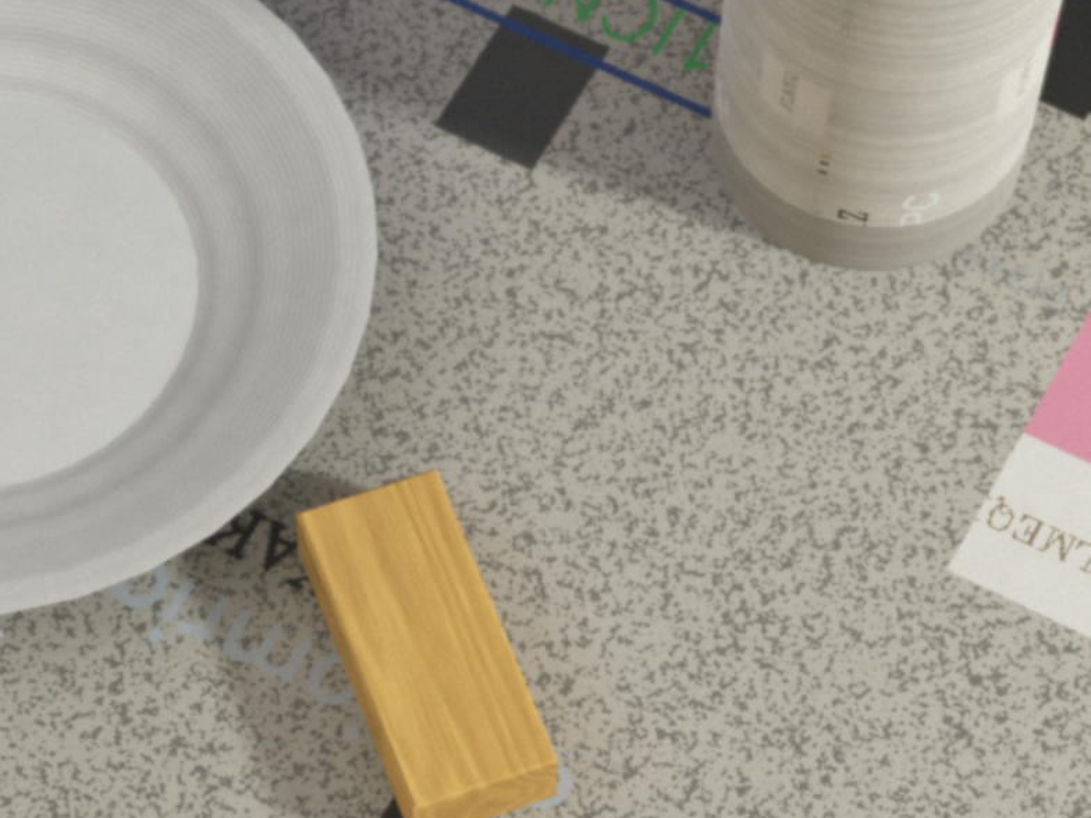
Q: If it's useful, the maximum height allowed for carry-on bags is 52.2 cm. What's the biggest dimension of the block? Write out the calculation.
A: Distance from the camera ≈ 67.6 cm
Edge pixels: (363, 493), (491, 816)
Span in the image = √((491 - 363)² + (816 - 493)²) = 347 px
Focal length ≈ 4020 px
Actual span = distance from the camera · span in the image / focal length = 67.6 · 347 / 4020 = 5.8 cm
